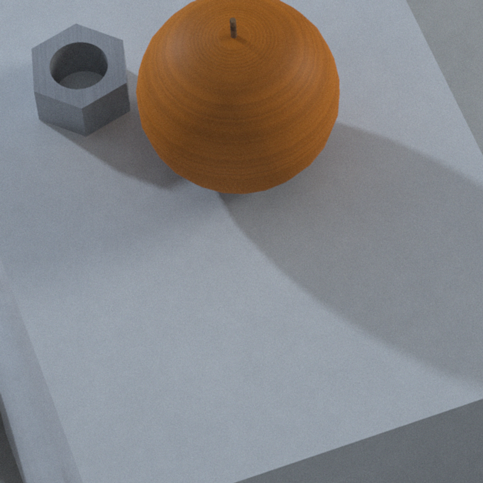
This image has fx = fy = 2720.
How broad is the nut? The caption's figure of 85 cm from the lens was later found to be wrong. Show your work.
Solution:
Depth: about 113.0 cm
Edges: (33, 83), (127, 76)
Span in the image = sqrt((127 - 33)^2 + (83 - 76)^2) = 94 px
Actual span = depth * span in the image / focal length = 113.0 * 94 / 2720 = 3.9 cm
